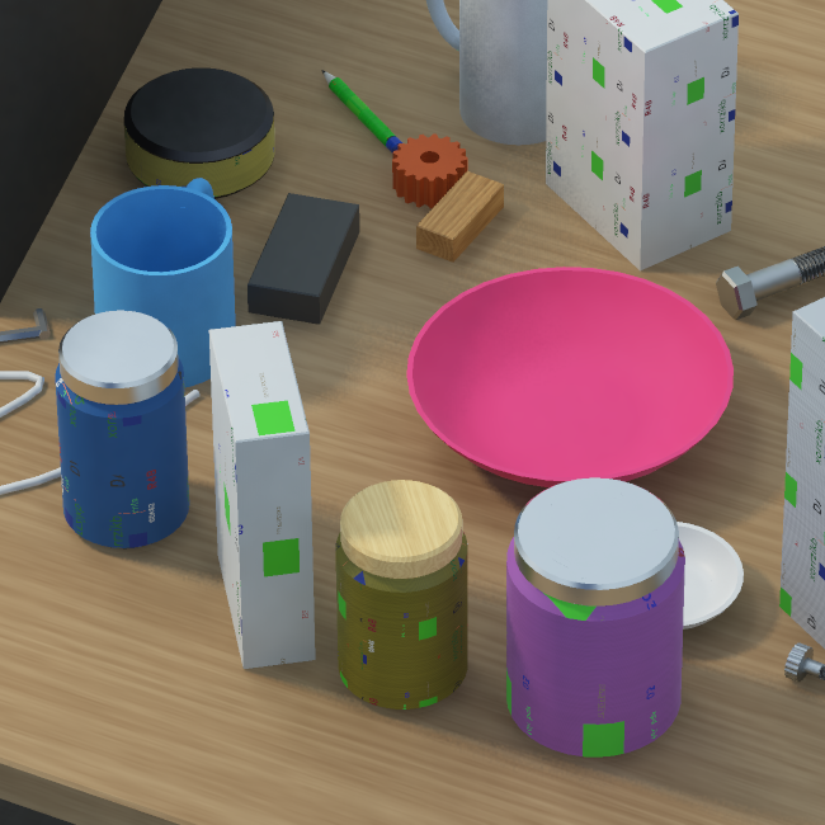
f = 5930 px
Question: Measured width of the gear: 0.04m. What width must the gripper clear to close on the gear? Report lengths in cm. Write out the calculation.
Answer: Actual size = 4.0 cm (from the question)
No estimate is needed, so the answer is 4.0 cm.
